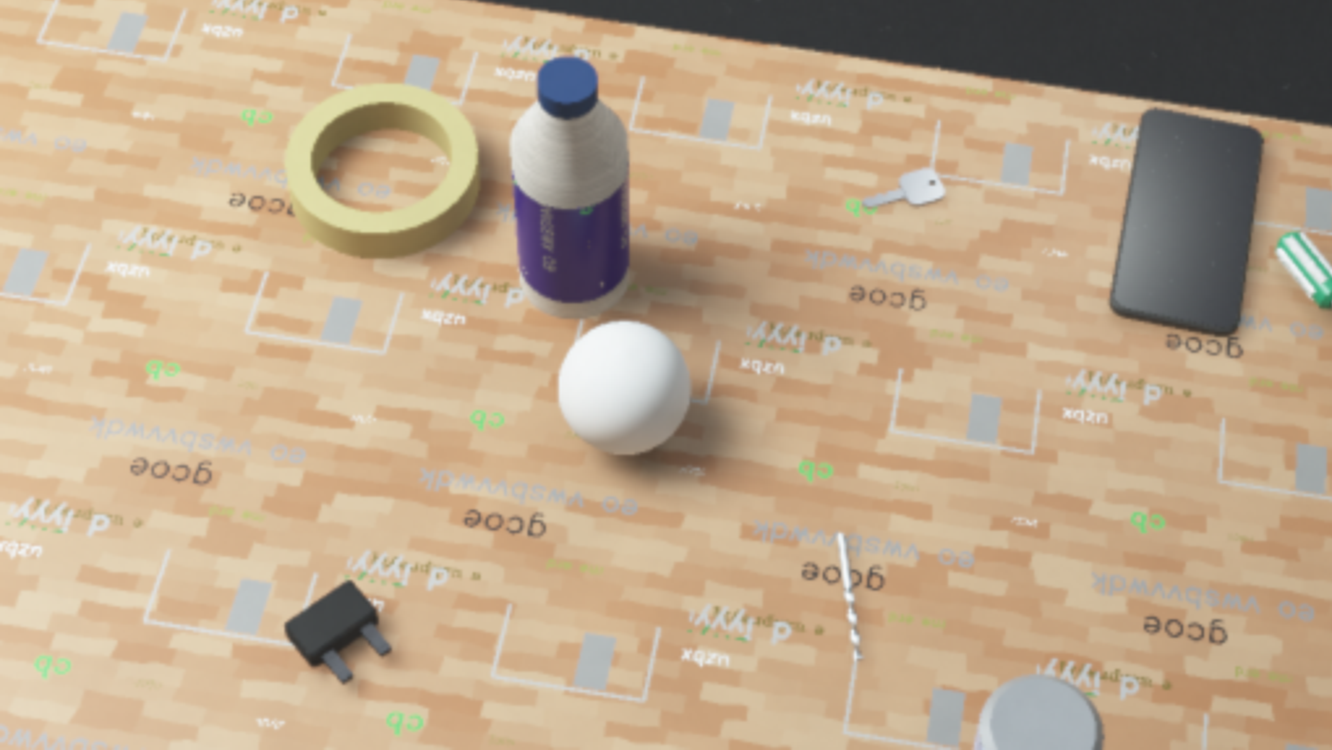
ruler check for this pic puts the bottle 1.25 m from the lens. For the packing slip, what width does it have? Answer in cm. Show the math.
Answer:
Depth ≈ 125.0 cm (your figure)
Edge pixels: (513, 186), (628, 186)
Span in the image = 628 - 513 = 115 px
Focal length ≈ 2580 px
Real span = depth · span in the image / focal length = 125.0 · 115 / 2580 = 5.6 cm
